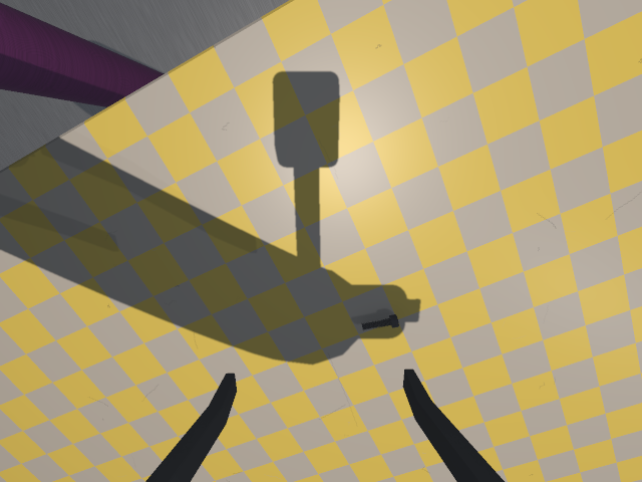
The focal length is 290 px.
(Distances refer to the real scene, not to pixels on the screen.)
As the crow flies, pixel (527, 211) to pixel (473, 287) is 62 millimeters.
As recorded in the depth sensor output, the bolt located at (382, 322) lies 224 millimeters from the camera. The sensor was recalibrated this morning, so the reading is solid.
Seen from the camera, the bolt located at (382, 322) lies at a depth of 224 millimeters.
